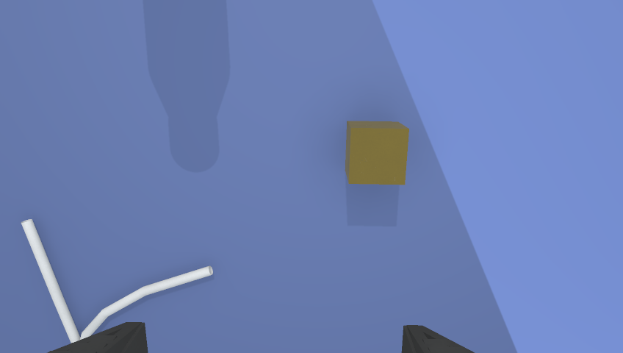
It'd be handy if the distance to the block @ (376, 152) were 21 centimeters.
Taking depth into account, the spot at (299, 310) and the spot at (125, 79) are 20 centimeters apart.
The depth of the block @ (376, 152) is 24 centimeters.
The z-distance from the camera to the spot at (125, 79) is 26 centimeters.
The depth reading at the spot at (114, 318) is 31 centimeters.
